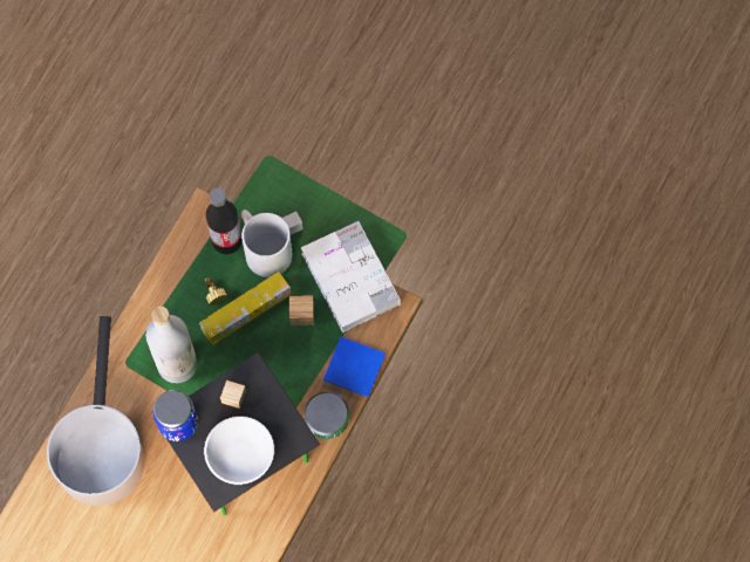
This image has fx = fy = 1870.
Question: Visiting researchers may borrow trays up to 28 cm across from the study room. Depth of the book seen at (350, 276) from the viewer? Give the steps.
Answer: True size ~ 18.3 cm
Edge pixels: (329, 235), (372, 317)
Size in pixels = sqrt((372 - 329)**2 + (317 - 235)**2) = 93 px
Distance = focal length * true size / size in pixels = 1870 * 18.3 / 93 = 368.0 cm
